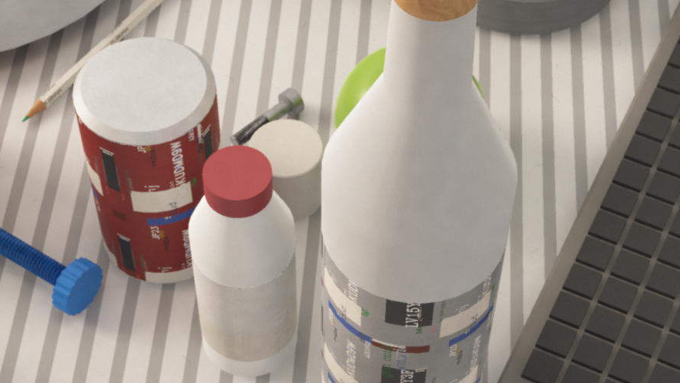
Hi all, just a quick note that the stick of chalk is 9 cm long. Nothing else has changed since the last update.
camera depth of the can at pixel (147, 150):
65 cm.
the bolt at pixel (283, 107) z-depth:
80 cm.
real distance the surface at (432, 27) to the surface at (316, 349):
29 cm.
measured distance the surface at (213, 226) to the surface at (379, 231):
12 cm.
